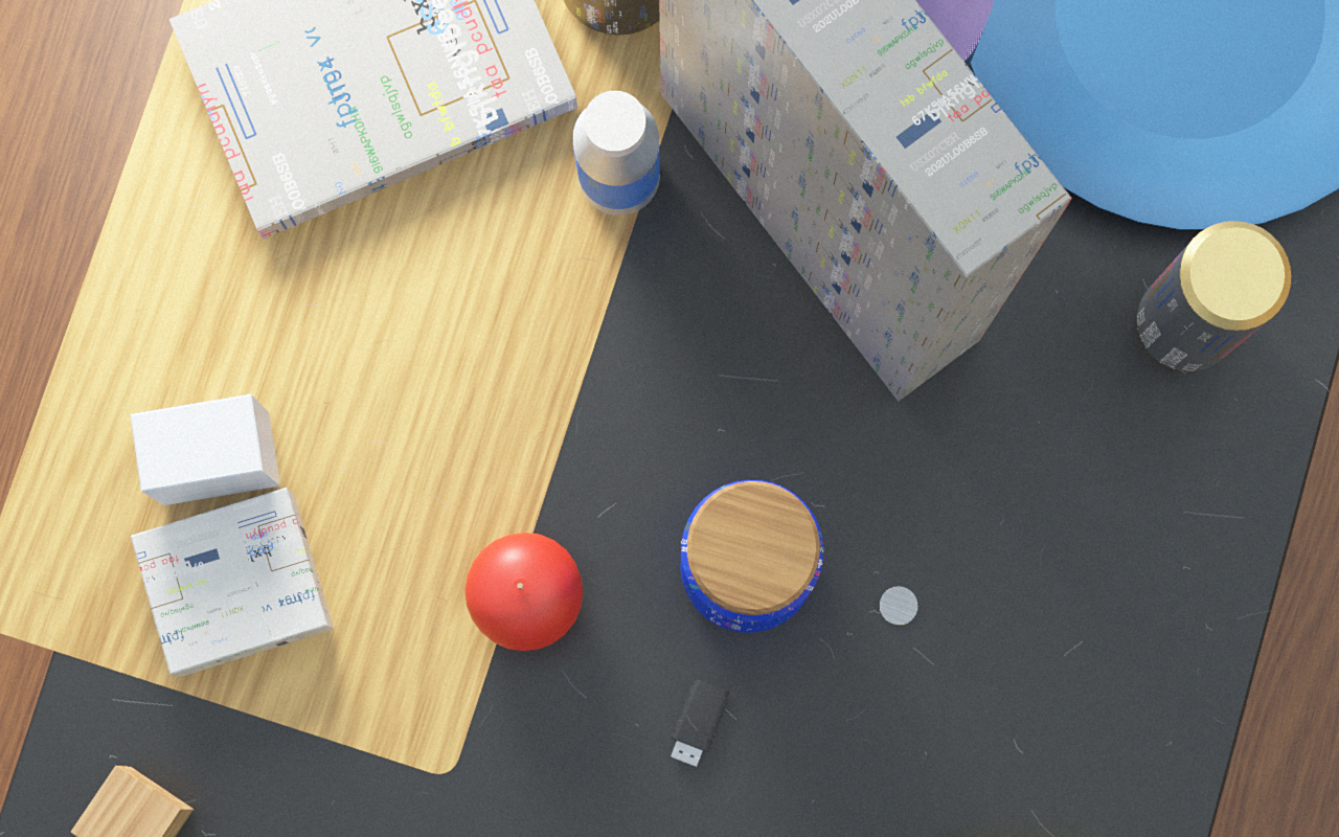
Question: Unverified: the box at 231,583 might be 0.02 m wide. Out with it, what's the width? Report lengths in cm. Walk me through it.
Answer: Distance ≈ 142.0 cm
Opposite edges: (150, 607), (312, 557)
Size in pixels = √((312 − 150)² + (607 − 557)²) = 170 px
Focal length ≈ 2800 px
Actual size = distance × size in pixels / focal length = 142.0 × 170 / 2800 = 8.6 cm
